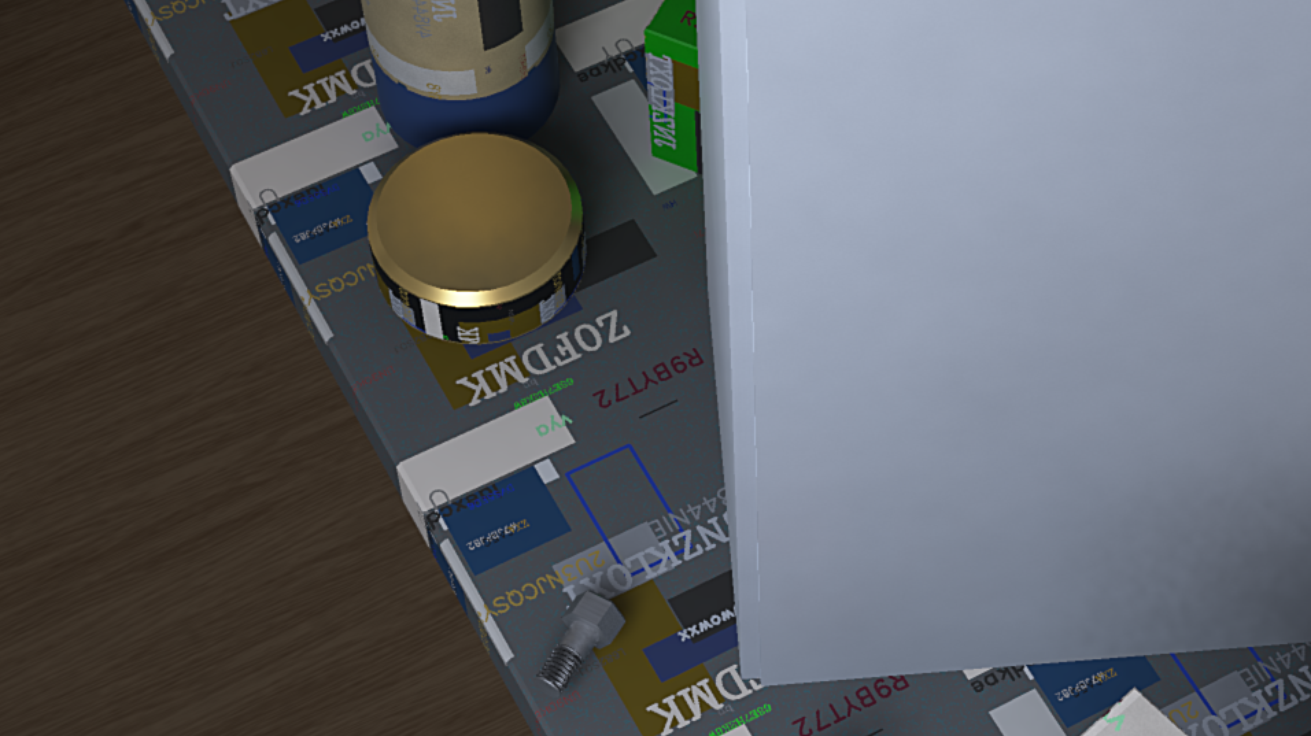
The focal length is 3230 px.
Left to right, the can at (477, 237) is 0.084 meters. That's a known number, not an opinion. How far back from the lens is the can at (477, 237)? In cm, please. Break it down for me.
Actual span ≈ 8.4 cm (as stated)
Opposite edges: (371, 249), (583, 226)
Apparent span = √((583 - 371)² + (249 - 226)²) = 213 px
Distance from the camera = focal length · actual span / apparent span = 3230 · 8.4 / 213 = 127.4 cm
